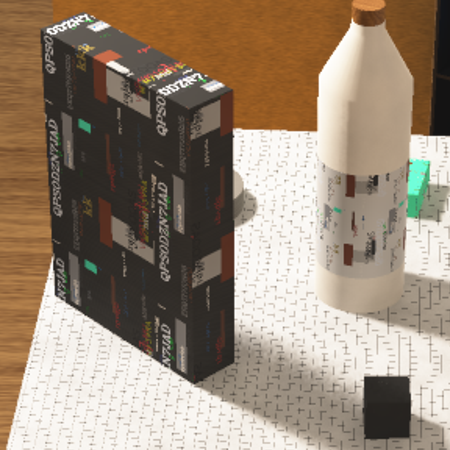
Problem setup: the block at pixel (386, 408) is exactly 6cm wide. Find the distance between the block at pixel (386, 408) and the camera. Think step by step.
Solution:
Actual size ≈ 6.0 cm (given)
Edge pixels: (363, 407), (410, 407)
Size in pixels = 410 - 363 = 47 px
Focal length ≈ 2250 px
Depth = focal length * actual size / size in pixels = 2250 * 6.0 / 47 = 287.2 cm
